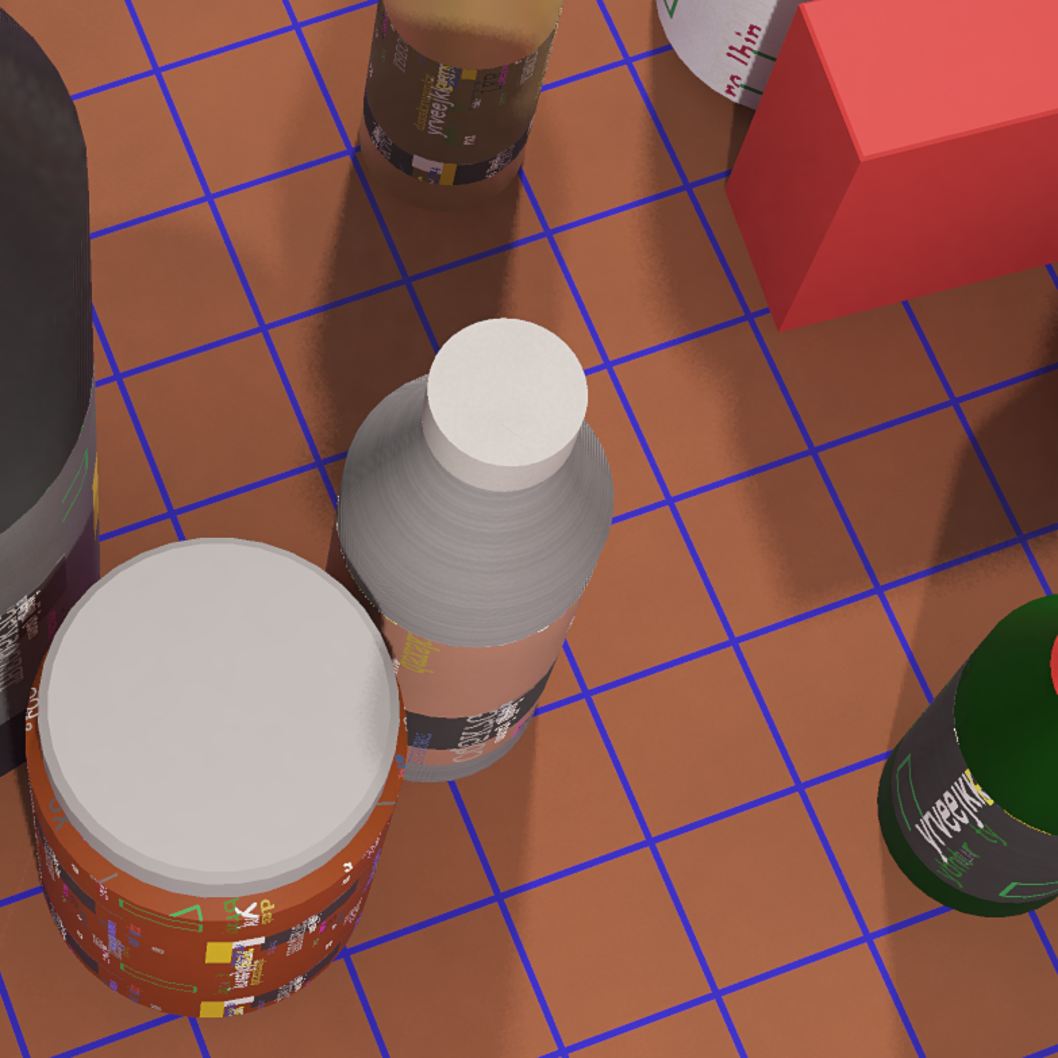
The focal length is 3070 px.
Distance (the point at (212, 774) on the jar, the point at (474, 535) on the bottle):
2.7in
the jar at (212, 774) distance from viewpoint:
23.5in
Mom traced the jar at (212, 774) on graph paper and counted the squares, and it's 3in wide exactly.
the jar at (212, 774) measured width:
3in
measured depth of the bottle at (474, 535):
23.8in
